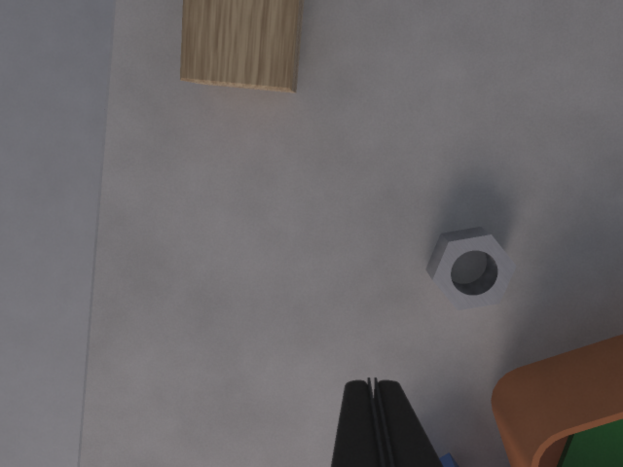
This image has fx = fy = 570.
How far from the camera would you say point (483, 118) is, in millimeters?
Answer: The camera is 250 mm from point (483, 118).
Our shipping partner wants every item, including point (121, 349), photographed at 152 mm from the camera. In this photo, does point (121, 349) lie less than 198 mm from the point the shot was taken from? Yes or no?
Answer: no
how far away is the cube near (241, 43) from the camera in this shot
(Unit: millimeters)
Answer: Close to 205 mm.
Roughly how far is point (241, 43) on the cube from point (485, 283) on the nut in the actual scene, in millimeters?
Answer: About 148 mm apart.
